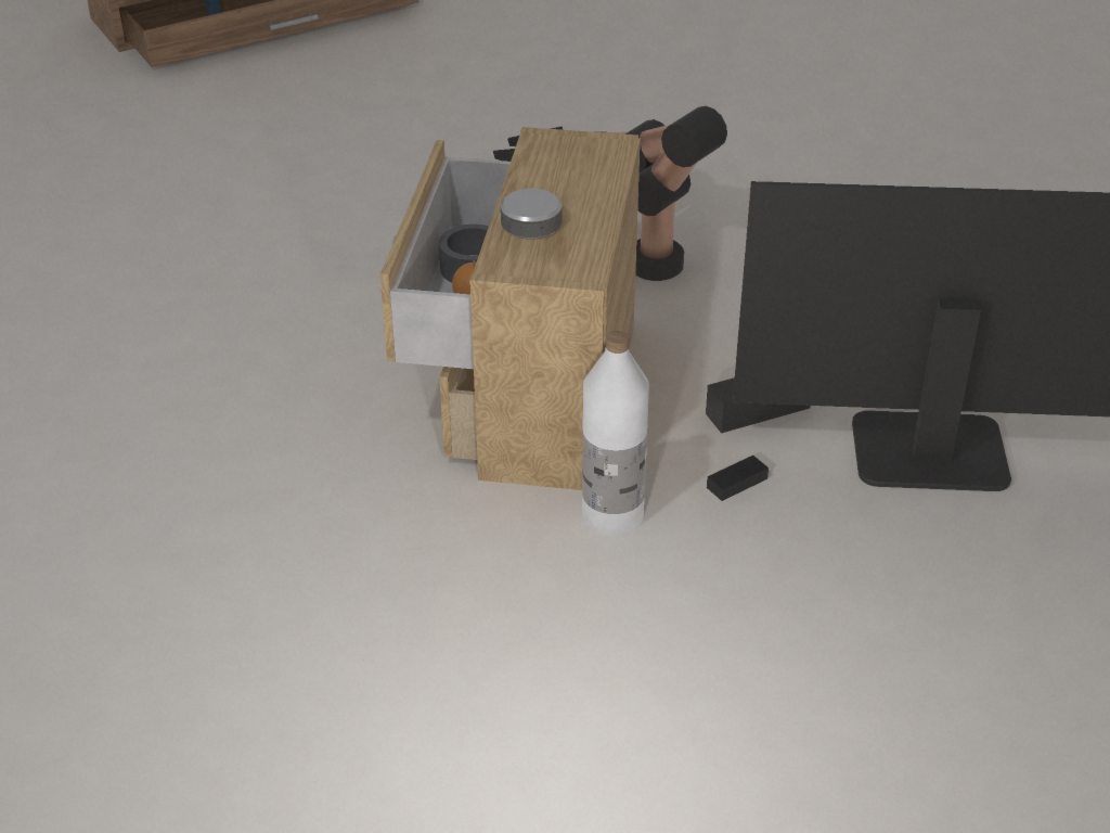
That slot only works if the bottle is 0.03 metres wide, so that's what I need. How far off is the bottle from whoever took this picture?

The range from the camera to the bottle is 2.17 metres.

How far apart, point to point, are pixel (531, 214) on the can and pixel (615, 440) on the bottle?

The distance from pixel (531, 214) on the can to pixel (615, 440) on the bottle is 0.33 metres.

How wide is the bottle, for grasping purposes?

Edge to edge, the bottle spans 0.08 metres.

